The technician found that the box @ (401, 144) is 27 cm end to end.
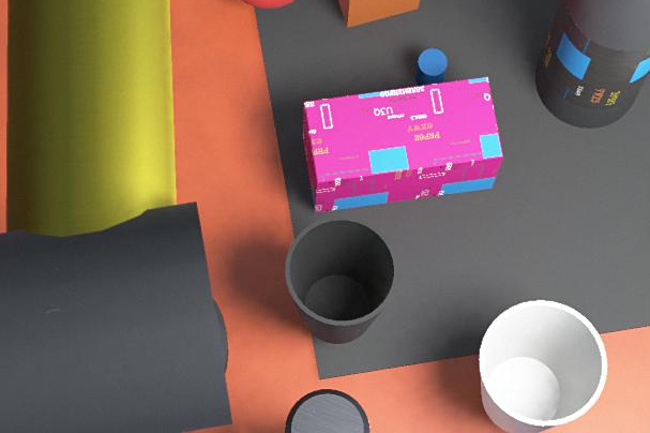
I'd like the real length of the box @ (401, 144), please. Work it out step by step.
Actual span ≈ 27.0 cm, as given
Answer: 27.0 cm
